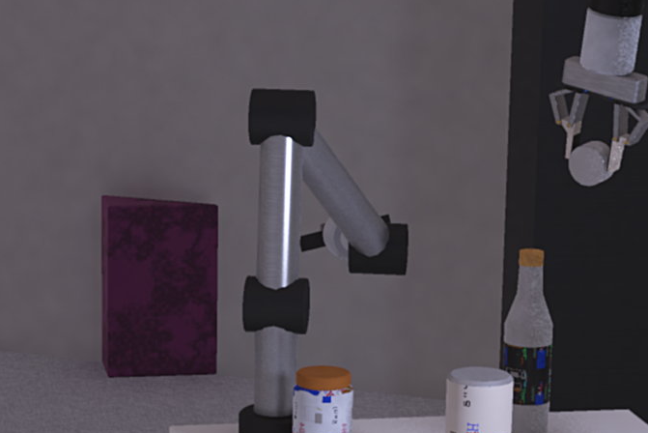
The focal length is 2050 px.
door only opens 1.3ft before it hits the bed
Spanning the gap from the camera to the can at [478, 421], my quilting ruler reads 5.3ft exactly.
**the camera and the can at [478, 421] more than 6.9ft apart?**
No.

